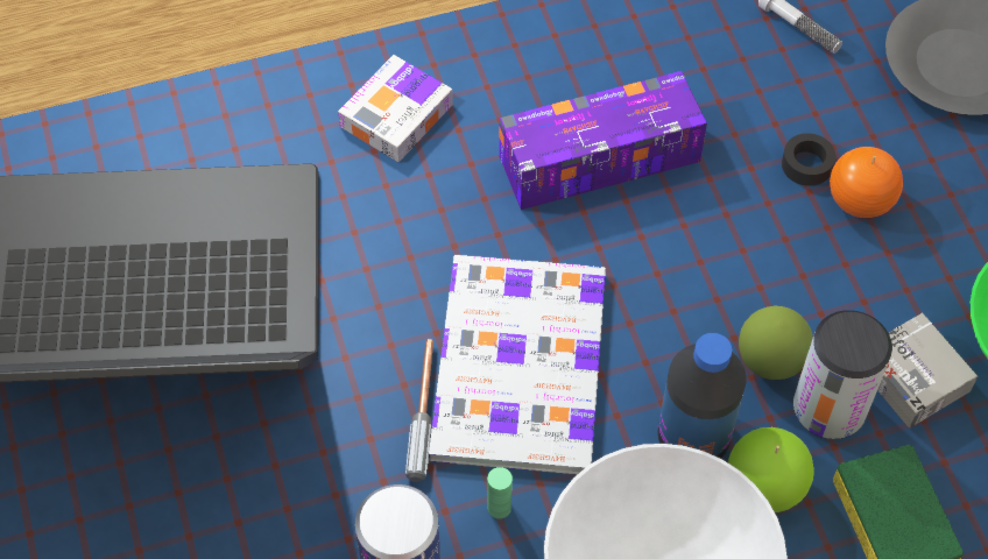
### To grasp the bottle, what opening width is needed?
about 0.06 metres

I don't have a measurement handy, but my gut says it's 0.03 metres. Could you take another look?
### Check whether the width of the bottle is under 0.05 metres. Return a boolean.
false

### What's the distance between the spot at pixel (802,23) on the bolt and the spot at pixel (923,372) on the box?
about 0.42 metres

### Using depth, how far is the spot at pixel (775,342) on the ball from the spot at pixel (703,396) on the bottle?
about 0.13 metres

